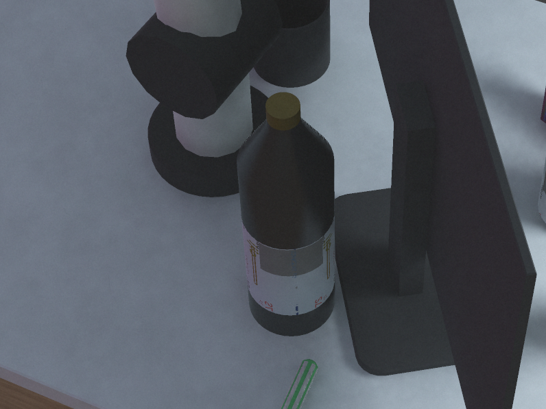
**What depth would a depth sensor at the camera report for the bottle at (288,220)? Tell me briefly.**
Somewhere near 1.36 m.

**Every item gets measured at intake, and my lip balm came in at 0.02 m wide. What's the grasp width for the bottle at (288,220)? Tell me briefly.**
The bottle at (288,220): about 0.09 m.

